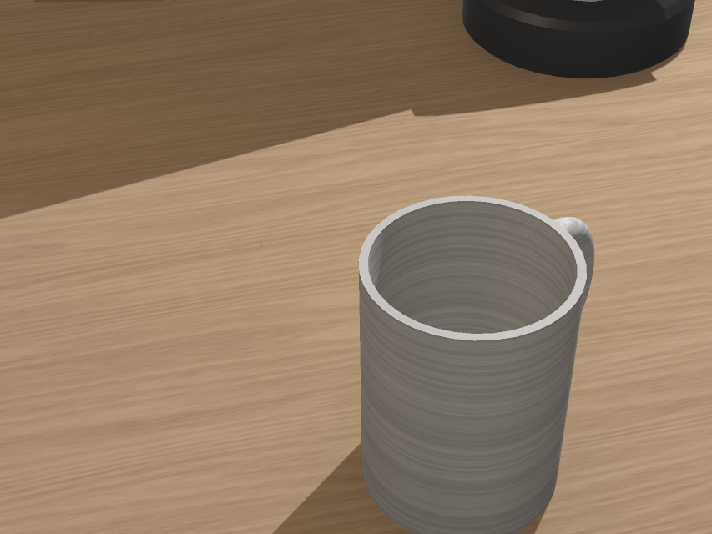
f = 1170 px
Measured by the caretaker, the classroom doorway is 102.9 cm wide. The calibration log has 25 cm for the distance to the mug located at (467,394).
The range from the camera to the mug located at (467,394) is 25 cm.
